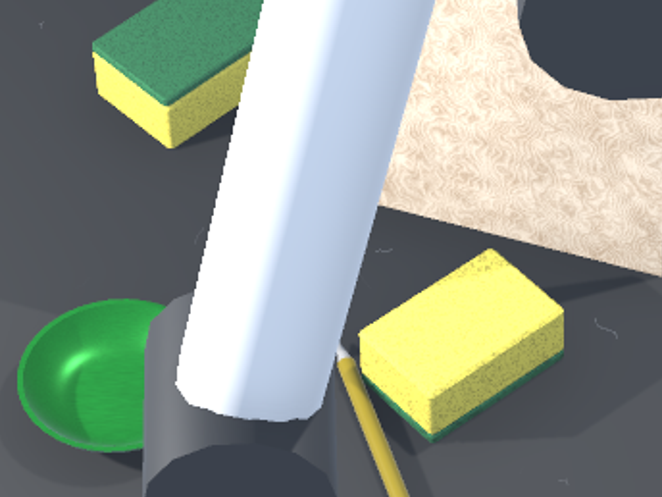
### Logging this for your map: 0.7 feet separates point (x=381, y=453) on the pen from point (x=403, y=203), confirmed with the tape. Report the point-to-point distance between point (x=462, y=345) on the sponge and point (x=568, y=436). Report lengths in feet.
0.3 feet

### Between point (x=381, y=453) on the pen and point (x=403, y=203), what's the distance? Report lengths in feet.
0.7 feet

